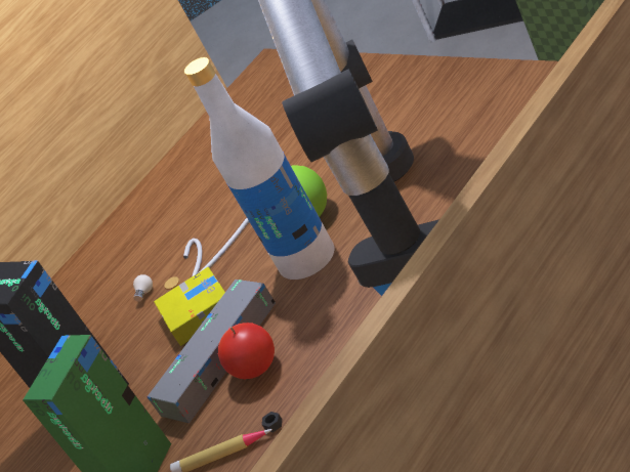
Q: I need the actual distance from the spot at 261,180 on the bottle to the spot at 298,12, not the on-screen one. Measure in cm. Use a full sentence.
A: The spot at 261,180 on the bottle and the spot at 298,12 are 37 cm apart.
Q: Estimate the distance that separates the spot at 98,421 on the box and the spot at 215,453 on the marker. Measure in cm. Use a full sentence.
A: From the spot at 98,421 on the box to the spot at 215,453 on the marker it is 13 cm.
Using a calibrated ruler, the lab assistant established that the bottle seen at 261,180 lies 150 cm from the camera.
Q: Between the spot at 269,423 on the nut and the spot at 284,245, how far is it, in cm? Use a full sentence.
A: From the spot at 269,423 on the nut to the spot at 284,245 it is 25 cm.
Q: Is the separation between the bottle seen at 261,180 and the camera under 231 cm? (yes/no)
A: yes
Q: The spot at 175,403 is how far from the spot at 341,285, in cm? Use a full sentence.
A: The direct distance between the spot at 341,285 and the spot at 175,403 works out to 25 cm.
